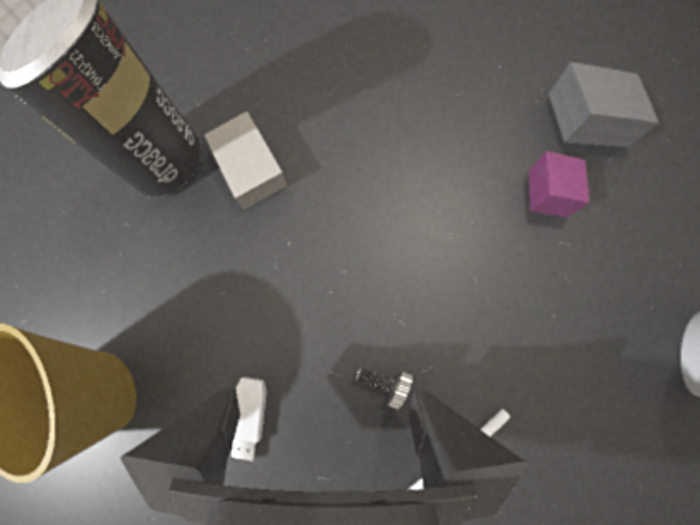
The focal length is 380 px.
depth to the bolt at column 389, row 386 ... 184 millimetres.
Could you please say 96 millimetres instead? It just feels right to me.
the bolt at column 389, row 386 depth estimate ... 184 millimetres.
